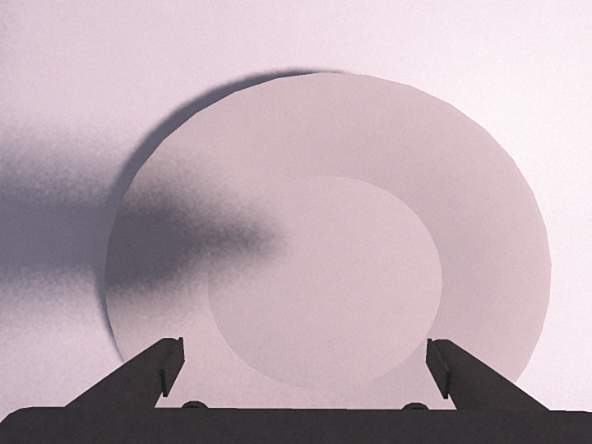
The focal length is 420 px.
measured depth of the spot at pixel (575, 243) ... 8.1 in.
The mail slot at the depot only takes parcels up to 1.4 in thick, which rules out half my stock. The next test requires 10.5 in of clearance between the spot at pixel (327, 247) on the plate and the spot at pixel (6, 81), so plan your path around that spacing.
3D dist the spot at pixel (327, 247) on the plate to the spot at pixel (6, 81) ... 6.4 in.
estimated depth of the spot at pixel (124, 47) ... 7.2 in.
